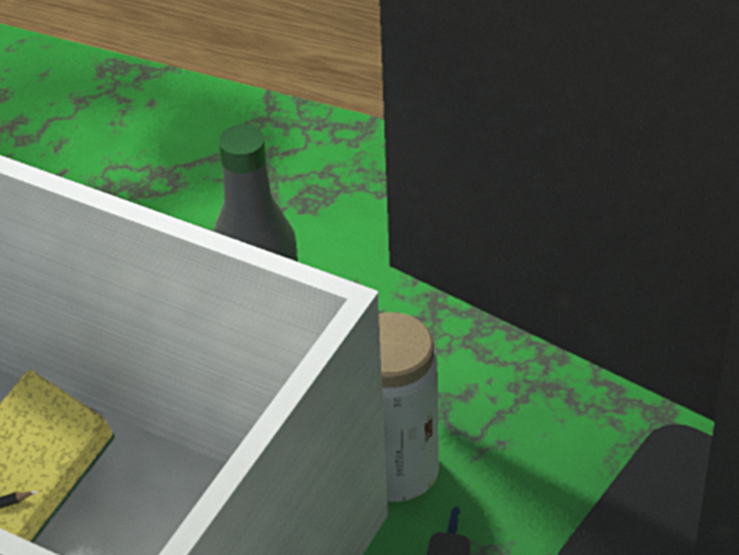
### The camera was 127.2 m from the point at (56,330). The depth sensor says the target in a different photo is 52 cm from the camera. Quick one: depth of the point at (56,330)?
About 127.2 cm, going by the photo. Is 127.2 m a typo?

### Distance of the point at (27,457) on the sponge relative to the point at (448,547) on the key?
28.8 cm or so.

